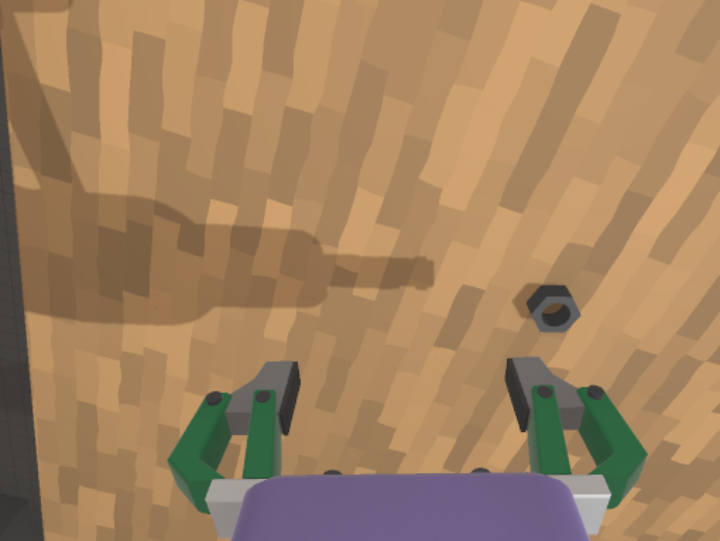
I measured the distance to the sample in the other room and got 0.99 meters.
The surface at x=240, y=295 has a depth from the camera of 0.22 meters.
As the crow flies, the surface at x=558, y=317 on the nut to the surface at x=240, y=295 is 0.15 meters.
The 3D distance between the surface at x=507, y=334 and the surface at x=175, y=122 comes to 0.17 meters.
